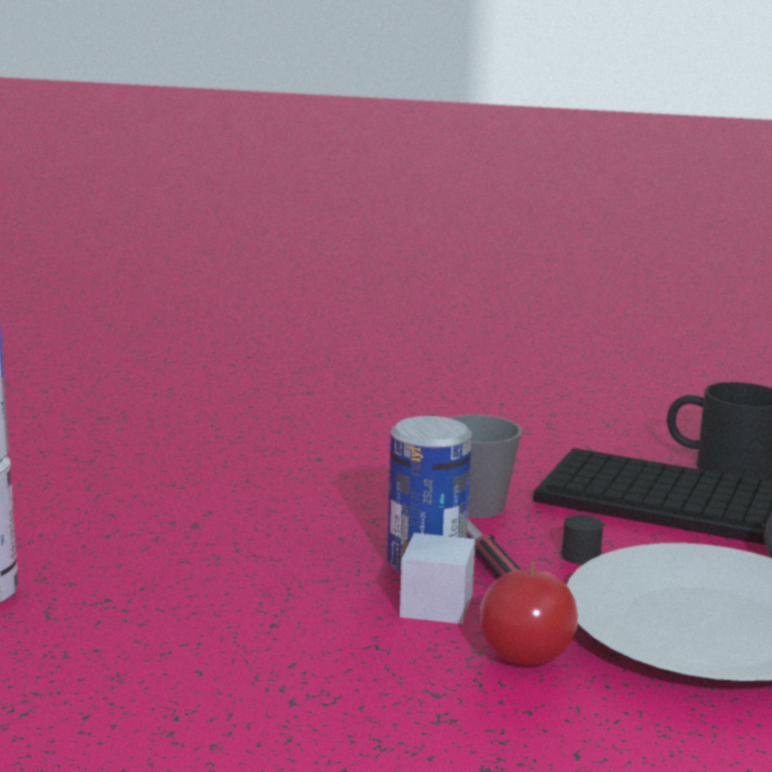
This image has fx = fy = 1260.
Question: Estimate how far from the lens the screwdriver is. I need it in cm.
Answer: 104.9

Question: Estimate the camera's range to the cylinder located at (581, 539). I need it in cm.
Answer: 106.8

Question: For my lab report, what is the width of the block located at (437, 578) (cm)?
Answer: 5.4

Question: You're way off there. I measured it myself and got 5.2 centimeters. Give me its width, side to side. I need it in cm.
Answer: 5.2

